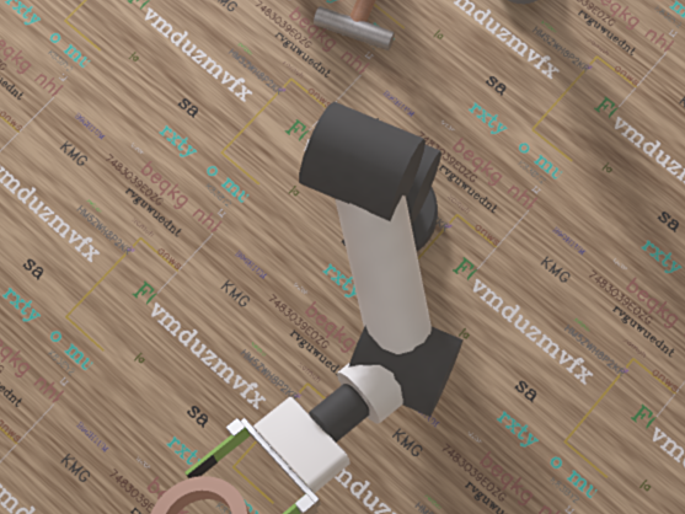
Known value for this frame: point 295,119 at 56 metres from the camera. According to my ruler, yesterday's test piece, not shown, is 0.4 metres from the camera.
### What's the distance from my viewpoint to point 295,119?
It looks closer to 1.78 metres, so I'd double-check that 56 metres.

